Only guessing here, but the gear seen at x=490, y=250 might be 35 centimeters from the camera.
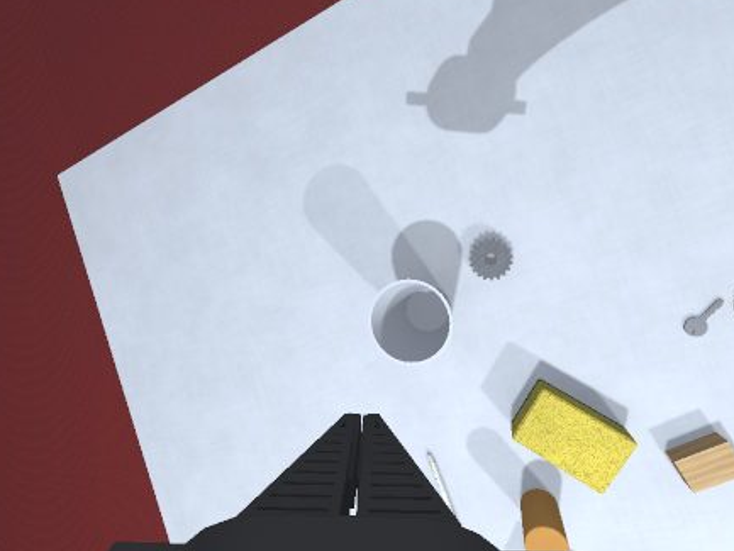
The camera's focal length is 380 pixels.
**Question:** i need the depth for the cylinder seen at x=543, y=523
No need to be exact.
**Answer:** I'd say 34 centimeters.

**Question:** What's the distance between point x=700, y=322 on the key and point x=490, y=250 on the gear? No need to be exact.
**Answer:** Approximately 21 centimeters.

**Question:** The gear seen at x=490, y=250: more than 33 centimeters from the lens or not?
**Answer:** Yes.

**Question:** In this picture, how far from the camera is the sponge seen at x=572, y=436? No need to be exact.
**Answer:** Around 35 centimeters.

